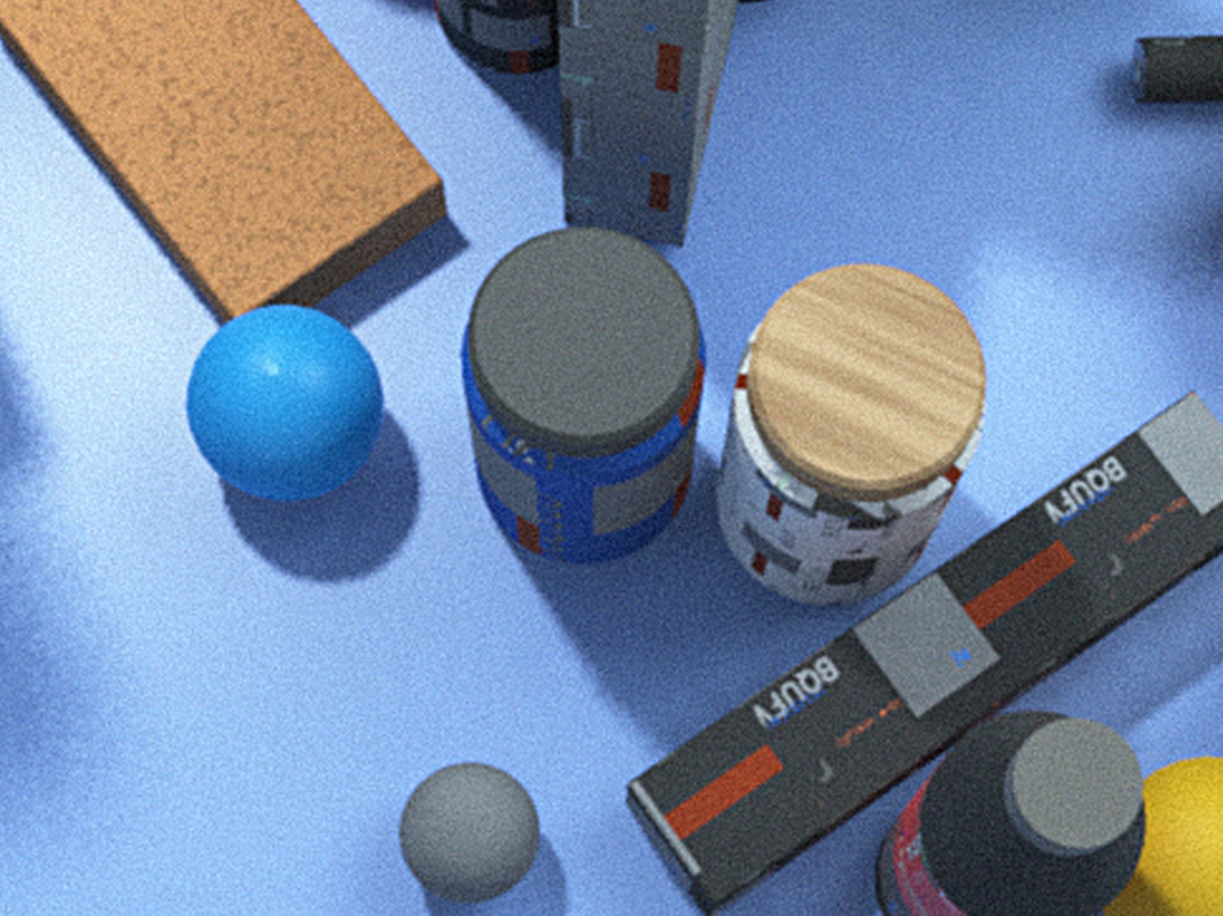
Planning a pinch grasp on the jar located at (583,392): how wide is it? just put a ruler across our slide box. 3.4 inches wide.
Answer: 2.4 inches
